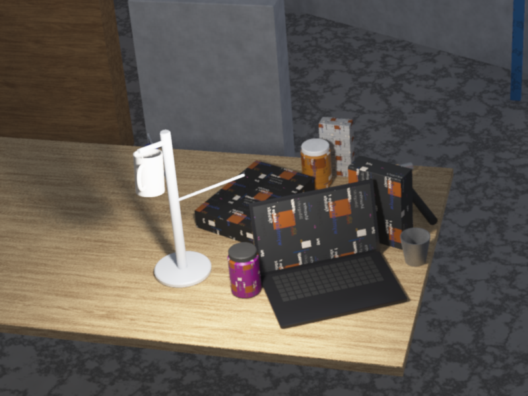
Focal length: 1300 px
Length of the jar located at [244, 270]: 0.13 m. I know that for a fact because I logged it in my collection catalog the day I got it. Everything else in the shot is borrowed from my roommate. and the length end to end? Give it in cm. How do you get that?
Real size = 13.0 cm, as given
So the length is 13.0 cm.
